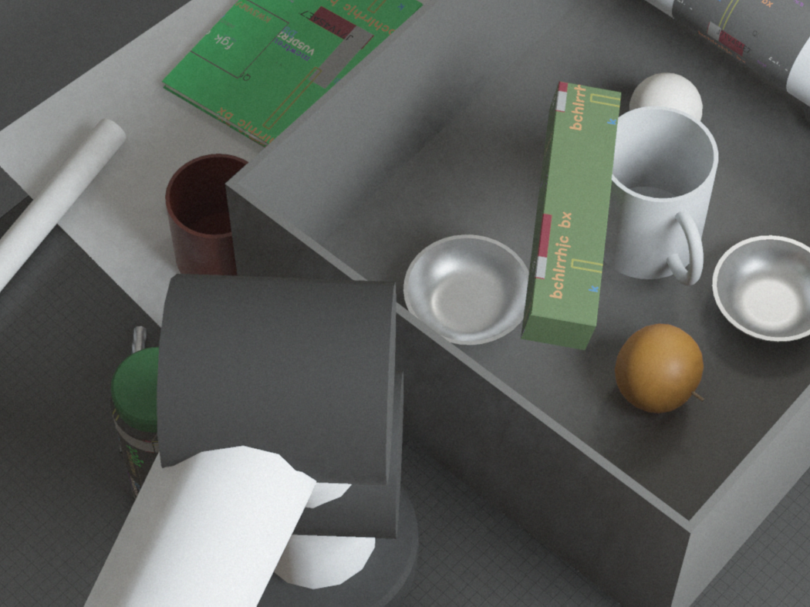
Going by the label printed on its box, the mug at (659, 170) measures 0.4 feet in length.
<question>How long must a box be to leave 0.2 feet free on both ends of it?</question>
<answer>0.8 feet</answer>
